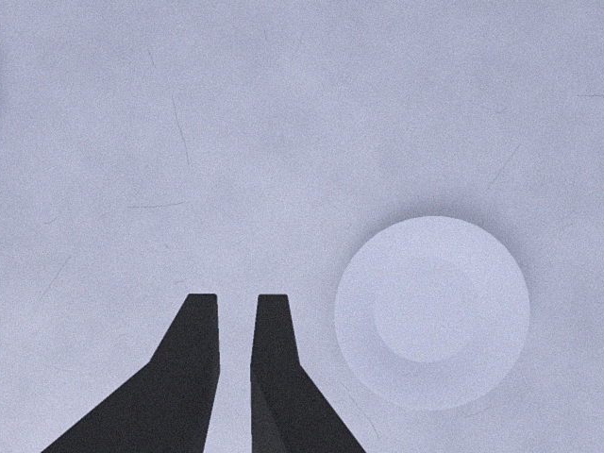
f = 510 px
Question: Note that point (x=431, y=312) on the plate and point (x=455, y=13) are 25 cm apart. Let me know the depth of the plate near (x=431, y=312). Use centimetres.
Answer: 43.4 cm

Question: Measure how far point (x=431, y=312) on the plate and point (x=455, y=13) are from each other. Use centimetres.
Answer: 25 cm

